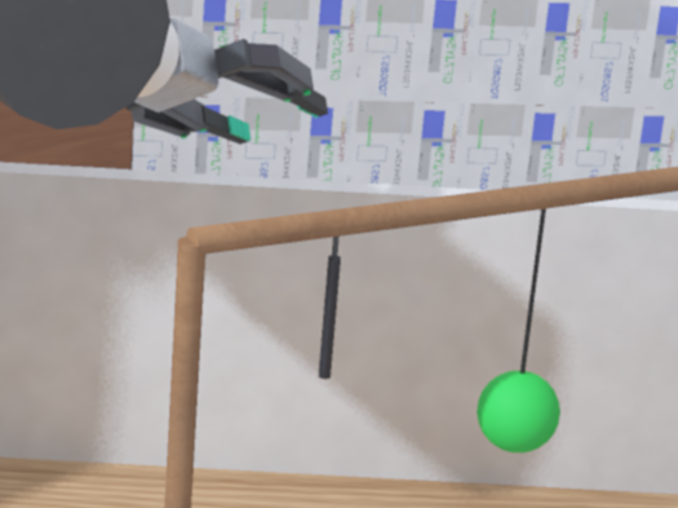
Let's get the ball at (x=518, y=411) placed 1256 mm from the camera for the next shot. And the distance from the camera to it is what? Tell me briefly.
Close to 913 mm.

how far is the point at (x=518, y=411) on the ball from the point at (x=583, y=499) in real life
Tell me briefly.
I get 543 mm.

